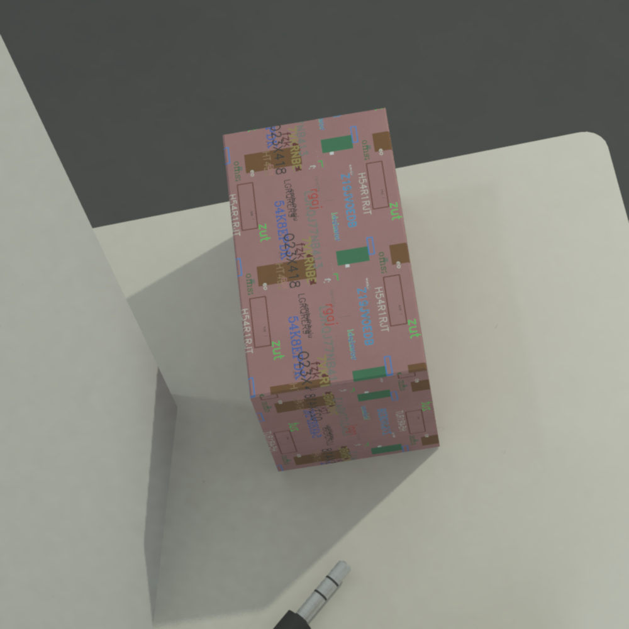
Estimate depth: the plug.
approximately 72.2cm
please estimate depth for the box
approximately 70.9cm
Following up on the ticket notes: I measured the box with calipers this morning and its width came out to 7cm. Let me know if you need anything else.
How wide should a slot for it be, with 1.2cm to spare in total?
8.2cm
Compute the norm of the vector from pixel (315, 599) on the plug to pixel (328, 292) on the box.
approximately 12.6cm
